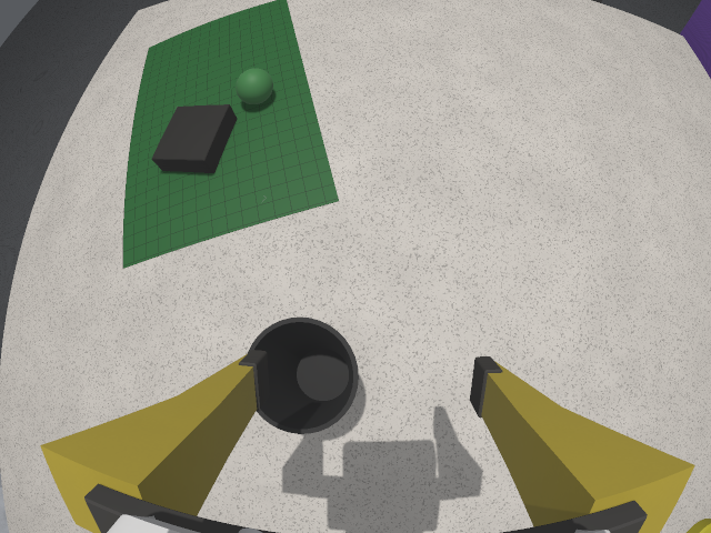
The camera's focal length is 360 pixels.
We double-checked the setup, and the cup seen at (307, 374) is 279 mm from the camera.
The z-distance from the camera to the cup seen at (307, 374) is 279 mm.
